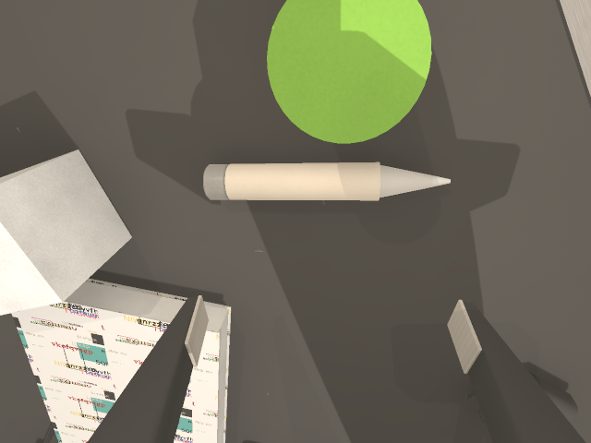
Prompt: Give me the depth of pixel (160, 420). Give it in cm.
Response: 10.6 cm.

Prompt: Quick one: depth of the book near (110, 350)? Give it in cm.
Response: I'd estimate 22.8 cm.

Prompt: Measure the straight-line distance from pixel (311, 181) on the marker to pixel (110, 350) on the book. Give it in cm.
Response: Just about 17.5 cm.

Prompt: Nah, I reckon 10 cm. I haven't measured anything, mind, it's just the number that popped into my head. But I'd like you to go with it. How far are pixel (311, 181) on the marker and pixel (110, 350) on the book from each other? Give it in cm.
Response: About 17.5 cm.

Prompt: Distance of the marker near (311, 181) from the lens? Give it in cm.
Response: Looks like 15.9 cm.

